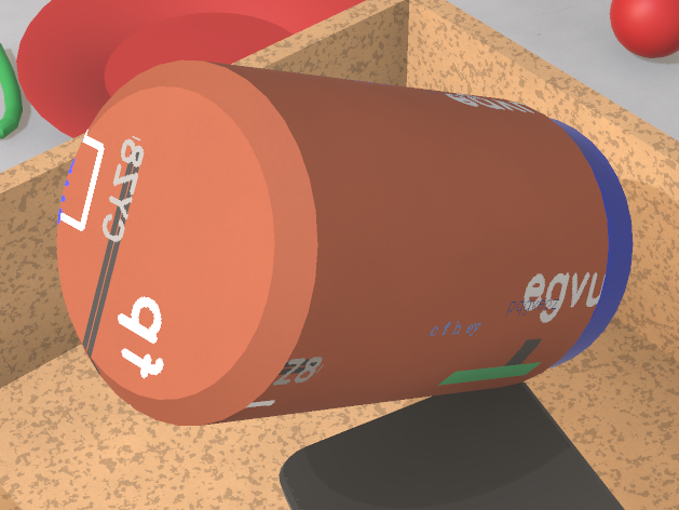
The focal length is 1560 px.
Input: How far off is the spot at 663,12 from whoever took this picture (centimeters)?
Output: ~59.8 cm
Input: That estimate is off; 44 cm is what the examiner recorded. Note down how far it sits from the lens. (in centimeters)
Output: 44 cm
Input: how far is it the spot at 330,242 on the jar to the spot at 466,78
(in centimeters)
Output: ~15.9 cm
